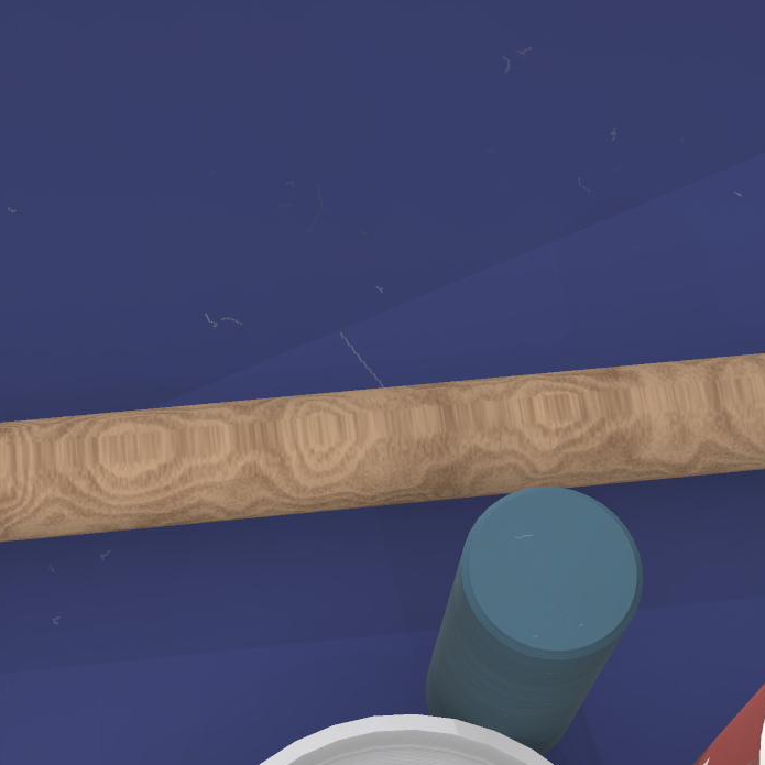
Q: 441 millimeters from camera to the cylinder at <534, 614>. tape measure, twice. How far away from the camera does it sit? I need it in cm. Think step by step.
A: Distance ~ 44.1 cm, as given
So the depth is 44.1 cm.
